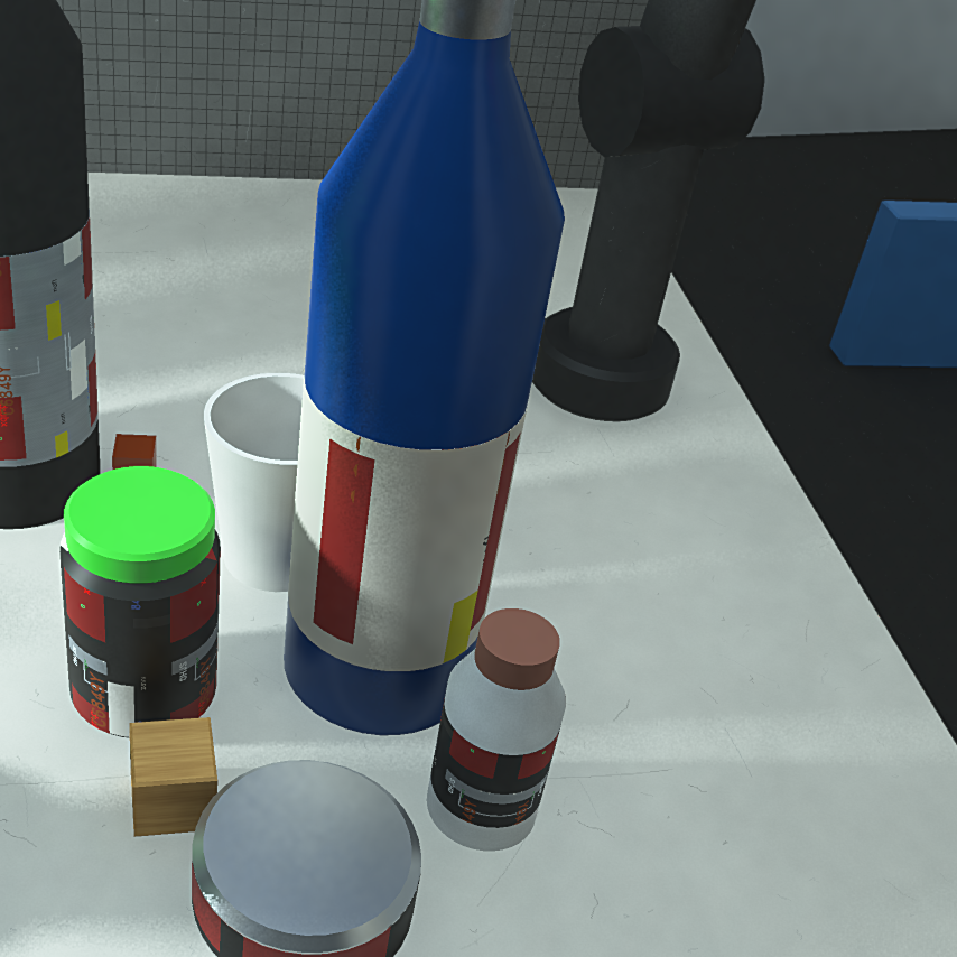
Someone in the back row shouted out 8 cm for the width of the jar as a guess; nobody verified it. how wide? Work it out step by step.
Distance ≈ 51.7 cm
Edges: (63, 602), (219, 602)
Apparent size = 219 - 63 = 156 px
Focal length ≈ 1280 px
Real size = distance × apparent size / focal length = 51.7 × 156 / 1280 = 6.3 cm
